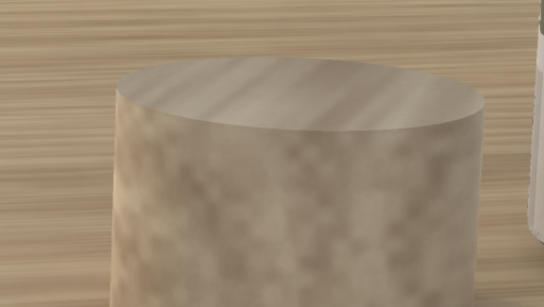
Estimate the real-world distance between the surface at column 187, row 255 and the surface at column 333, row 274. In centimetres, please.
1.7 centimetres
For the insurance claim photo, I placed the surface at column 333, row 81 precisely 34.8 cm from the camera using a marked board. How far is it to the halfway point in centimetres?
17.4 centimetres
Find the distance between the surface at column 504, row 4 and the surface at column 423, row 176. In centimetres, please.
25.5 centimetres
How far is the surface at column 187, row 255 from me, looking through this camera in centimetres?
32.6 centimetres
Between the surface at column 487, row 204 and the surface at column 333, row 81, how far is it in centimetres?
6.5 centimetres
